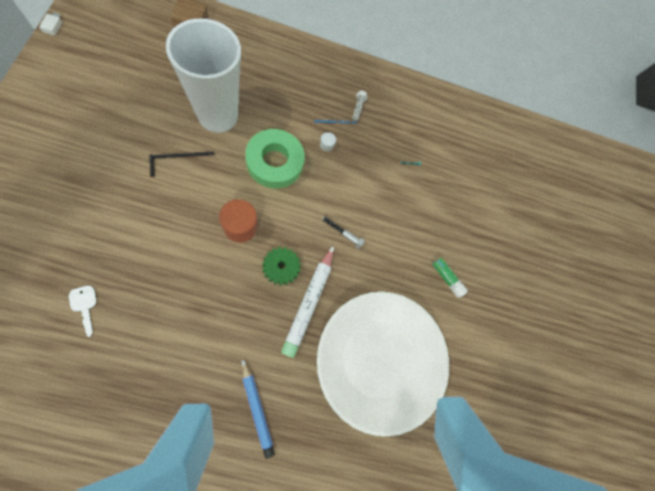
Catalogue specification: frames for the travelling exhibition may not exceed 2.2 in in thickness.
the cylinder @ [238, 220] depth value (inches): 14.6
